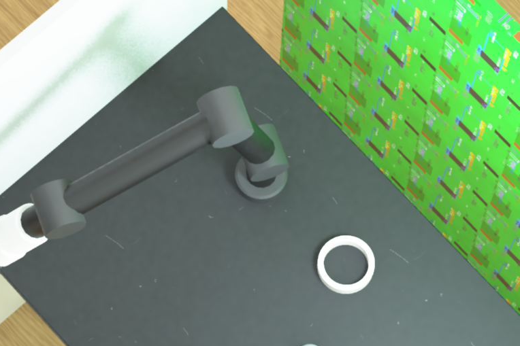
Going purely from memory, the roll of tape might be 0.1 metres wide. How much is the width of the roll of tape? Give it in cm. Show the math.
Distance from the camera ≈ 393.2 cm
Edges: (318, 264), (374, 264)
Span in the image = 374 − 318 = 56 px
Focal length ≈ 2380 px
Actual span = distance from the camera × span in the image ÷ focal length = 393.2 × 56 ÷ 2380 = 9.3 cm
